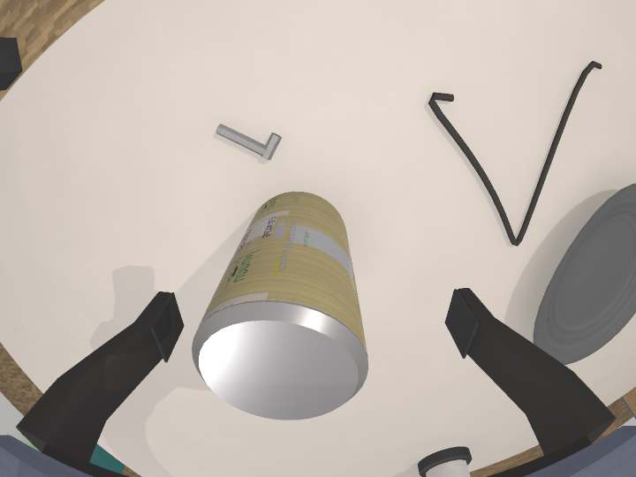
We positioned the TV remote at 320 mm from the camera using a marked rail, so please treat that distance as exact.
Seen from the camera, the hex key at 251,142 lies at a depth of 177 mm.
